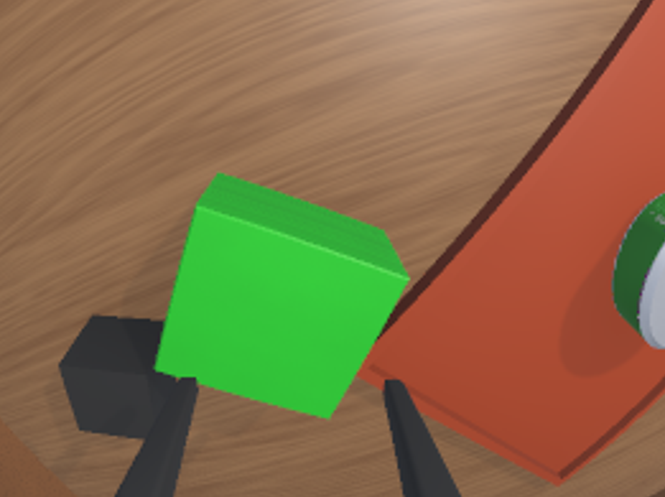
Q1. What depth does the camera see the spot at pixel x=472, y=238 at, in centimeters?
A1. 18.3 centimeters.

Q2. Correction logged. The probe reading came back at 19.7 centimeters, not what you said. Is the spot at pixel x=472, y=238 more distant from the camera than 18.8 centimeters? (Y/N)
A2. Y.

